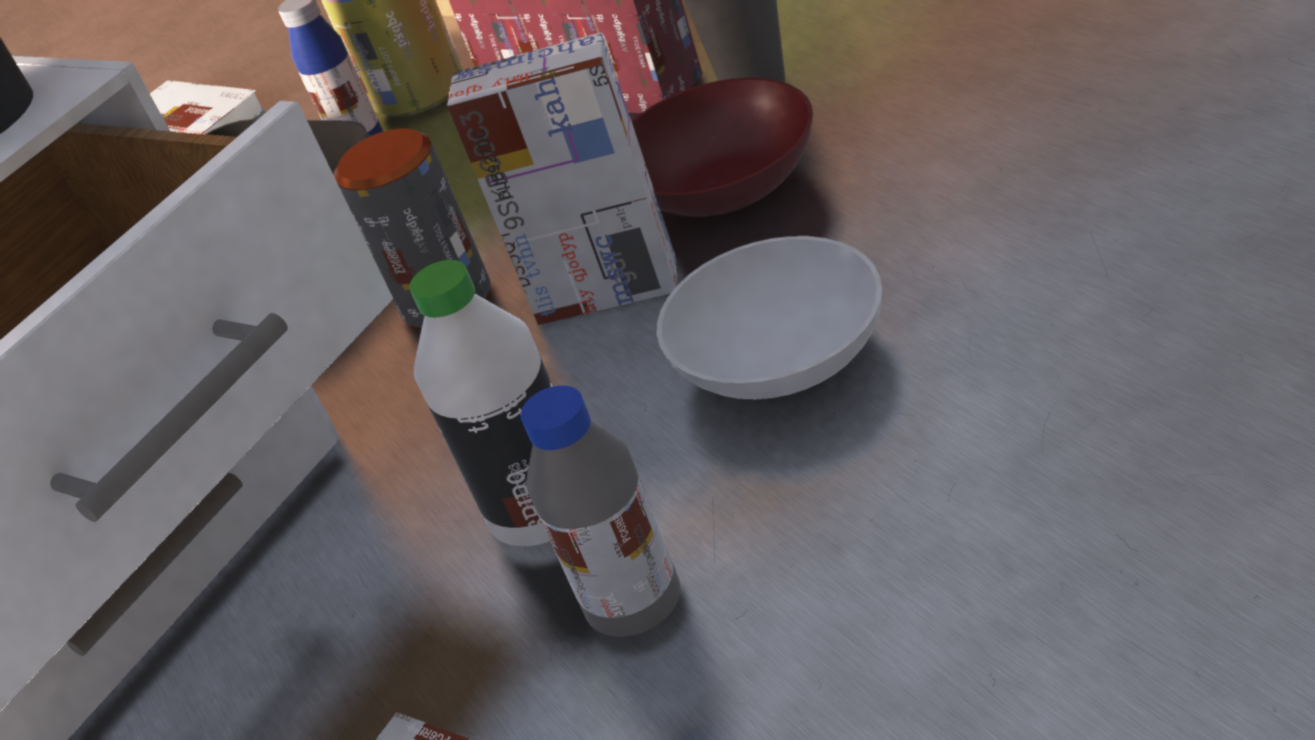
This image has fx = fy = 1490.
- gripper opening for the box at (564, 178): 9.8 cm
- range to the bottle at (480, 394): 74.7 cm
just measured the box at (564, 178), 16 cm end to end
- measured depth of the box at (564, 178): 83.3 cm
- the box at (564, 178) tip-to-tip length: 16 cm
